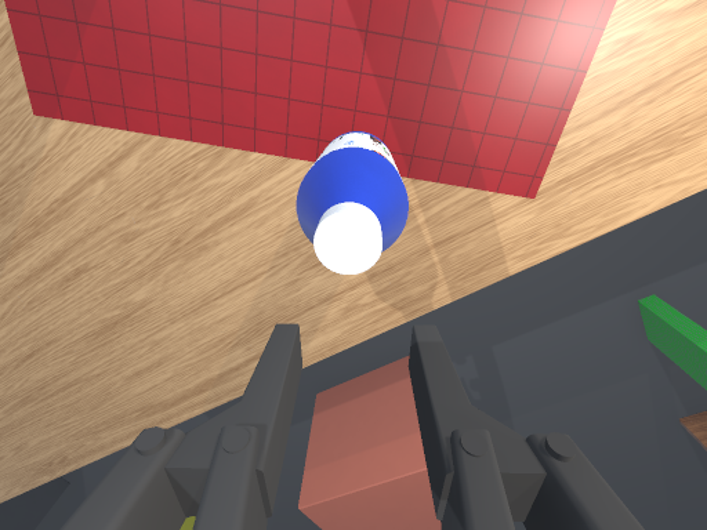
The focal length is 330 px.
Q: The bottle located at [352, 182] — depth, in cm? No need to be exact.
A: The distance between the lens and the bottle located at [352, 182] is 16 cm.
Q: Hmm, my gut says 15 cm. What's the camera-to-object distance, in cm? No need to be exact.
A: Seen from the camera, the bottle located at [352, 182] lies at a depth of 16 cm.
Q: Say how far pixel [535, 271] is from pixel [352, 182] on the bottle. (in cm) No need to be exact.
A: Taking depth into account, pixel [352, 182] on the bottle and pixel [535, 271] are 138 cm apart.
